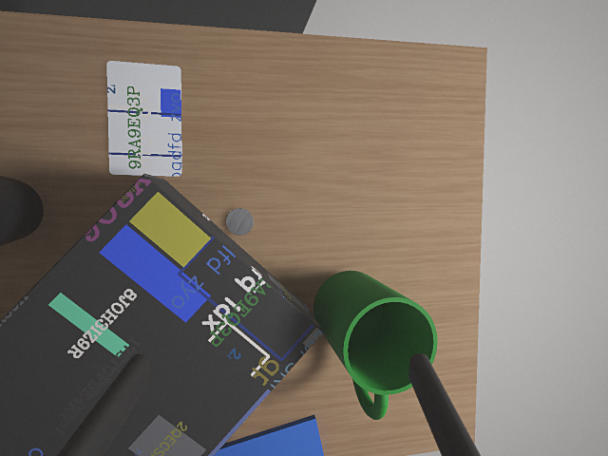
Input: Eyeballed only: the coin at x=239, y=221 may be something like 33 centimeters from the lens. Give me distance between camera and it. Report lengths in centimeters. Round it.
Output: about 31 centimeters
